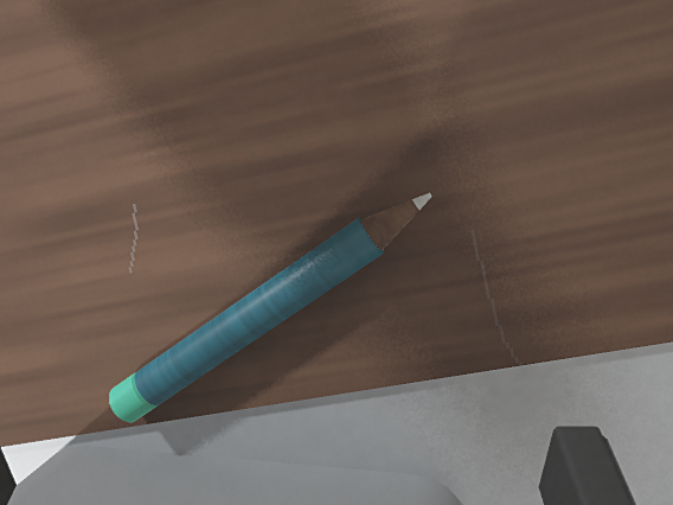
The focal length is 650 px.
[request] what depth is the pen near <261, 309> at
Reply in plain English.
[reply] 151 millimetres or so.
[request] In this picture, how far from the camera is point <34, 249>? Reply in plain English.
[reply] Roughly 167 millimetres.
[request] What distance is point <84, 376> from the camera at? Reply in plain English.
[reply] 170 millimetres.
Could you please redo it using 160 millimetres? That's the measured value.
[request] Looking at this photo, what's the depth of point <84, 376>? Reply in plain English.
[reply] Based on your figure, 160 millimetres.
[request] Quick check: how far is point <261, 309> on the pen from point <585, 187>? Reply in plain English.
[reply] Straight line: 74 millimetres.
